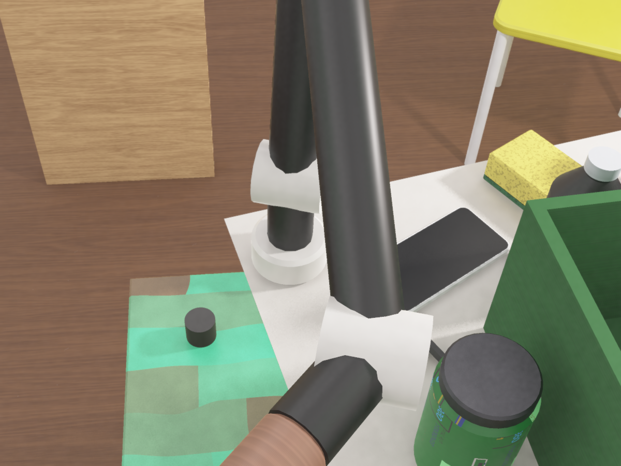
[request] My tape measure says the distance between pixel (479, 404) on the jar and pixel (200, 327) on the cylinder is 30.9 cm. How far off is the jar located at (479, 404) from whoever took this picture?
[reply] 64.9 cm
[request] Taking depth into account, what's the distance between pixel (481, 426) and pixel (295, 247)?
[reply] 30.7 cm
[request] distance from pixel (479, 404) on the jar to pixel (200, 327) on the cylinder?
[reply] 30.9 cm
